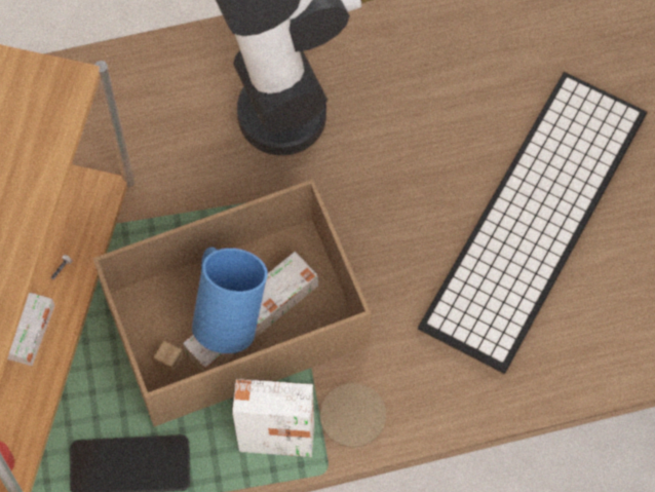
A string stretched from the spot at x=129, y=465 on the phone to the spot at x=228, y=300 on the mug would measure 0.26 m.
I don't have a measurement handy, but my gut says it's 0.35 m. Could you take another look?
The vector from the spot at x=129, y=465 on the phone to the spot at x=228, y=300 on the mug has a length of 0.26 m.
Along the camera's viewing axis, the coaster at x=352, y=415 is 2.42 m out.
